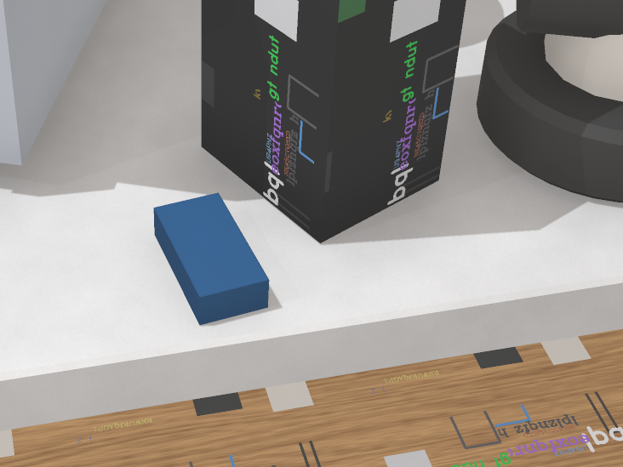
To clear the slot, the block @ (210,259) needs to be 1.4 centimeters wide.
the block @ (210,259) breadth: 2.9 centimeters.
